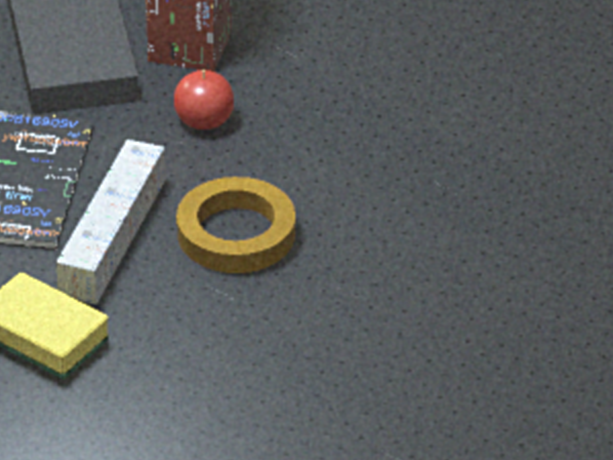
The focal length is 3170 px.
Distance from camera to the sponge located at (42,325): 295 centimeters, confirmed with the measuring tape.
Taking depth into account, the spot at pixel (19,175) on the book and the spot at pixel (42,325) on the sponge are 25 centimeters apart.
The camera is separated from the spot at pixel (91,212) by 305 centimeters.
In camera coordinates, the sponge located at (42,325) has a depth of 295 centimeters.
